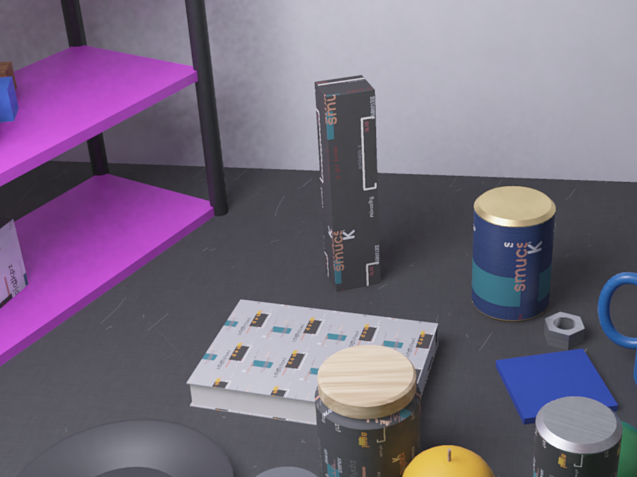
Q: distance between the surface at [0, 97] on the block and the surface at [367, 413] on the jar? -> 49.6 centimetres.
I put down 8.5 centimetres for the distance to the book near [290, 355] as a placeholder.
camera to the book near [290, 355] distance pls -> 88 centimetres.
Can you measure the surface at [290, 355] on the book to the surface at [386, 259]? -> 21.7 centimetres.
